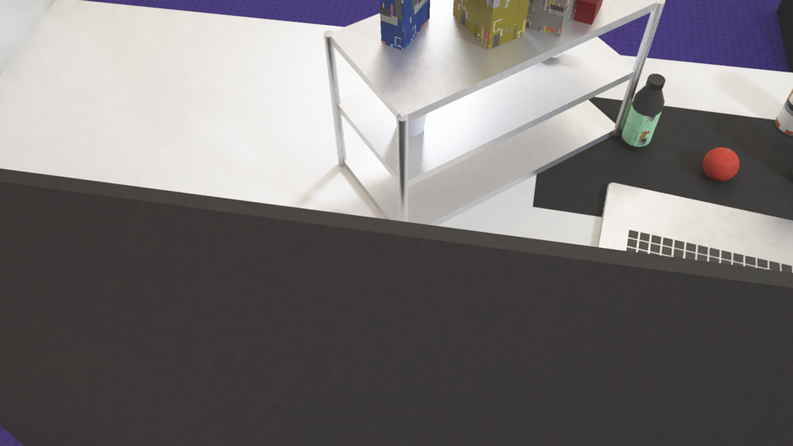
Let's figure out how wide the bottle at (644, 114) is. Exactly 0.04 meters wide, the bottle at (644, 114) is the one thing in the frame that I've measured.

0.04 meters

